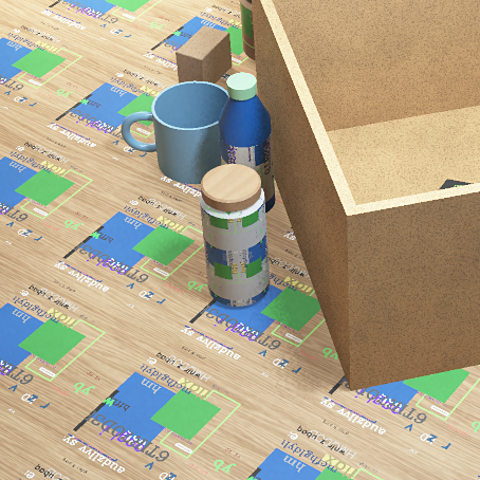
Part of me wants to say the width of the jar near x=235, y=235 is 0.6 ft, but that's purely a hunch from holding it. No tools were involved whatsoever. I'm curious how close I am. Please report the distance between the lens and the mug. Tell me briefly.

The mug is at a depth of 5.5 ft.

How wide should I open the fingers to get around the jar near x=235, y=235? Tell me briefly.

The span of the jar near x=235, y=235 from edge to edge is 0.2 ft.

